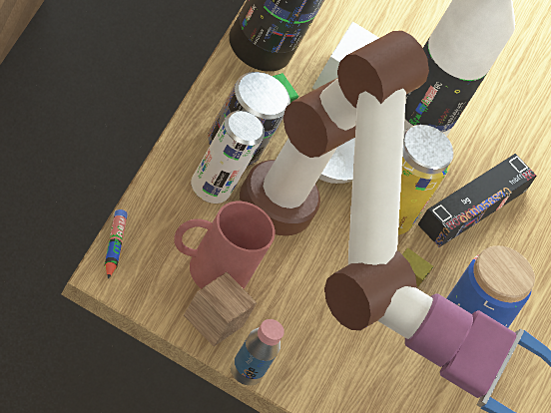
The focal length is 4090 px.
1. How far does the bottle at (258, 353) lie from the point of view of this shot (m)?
4.97 m
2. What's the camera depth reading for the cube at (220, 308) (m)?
5 m
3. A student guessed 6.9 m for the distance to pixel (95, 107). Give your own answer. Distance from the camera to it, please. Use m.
6.42 m
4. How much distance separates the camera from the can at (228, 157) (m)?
5.09 m
